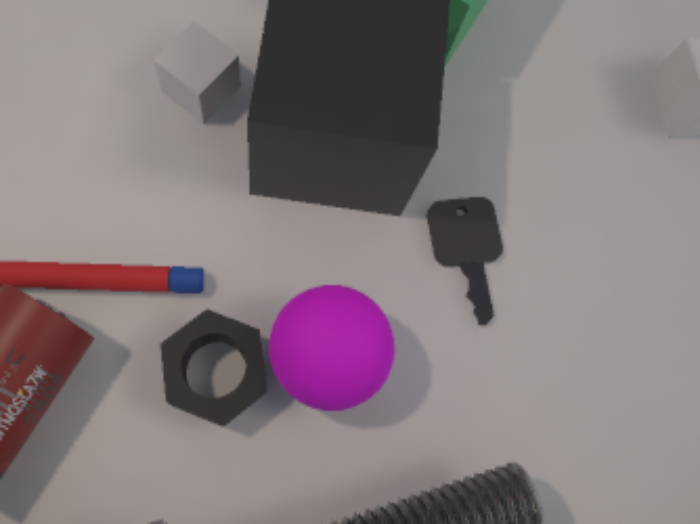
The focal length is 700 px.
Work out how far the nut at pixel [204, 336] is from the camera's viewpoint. 0.222 m.
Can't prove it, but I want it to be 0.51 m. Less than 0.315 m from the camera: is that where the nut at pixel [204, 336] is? Yes.
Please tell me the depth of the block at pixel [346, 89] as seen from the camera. 0.207 m.
